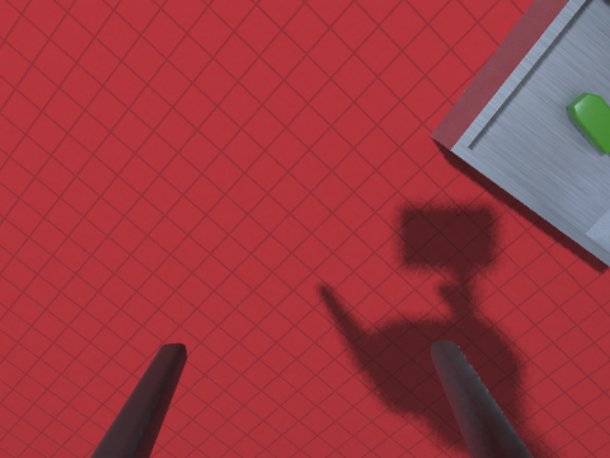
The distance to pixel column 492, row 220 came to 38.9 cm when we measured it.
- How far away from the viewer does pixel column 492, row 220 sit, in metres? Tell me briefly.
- According to the information above, 0.389 m.
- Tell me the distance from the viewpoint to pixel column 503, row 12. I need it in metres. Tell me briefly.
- Depth: 0.338 m.
